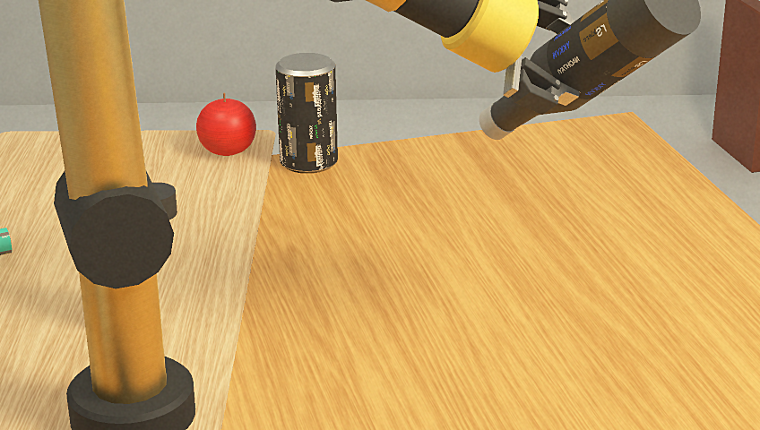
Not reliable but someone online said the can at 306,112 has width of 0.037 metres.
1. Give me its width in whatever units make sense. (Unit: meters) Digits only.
0.064
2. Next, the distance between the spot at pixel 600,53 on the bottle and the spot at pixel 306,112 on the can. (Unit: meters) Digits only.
0.52
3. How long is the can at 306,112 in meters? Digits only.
0.133
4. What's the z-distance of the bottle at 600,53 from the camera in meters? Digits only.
1.131
